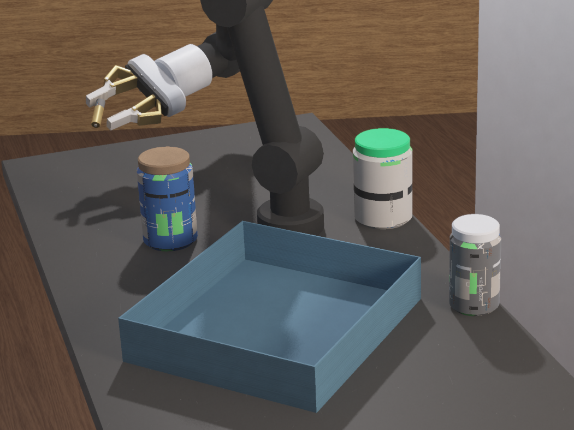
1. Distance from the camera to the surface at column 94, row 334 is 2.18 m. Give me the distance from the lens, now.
According to the information above, 2.18 m.
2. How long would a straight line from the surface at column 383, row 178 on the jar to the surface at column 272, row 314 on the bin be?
I get 0.37 m.
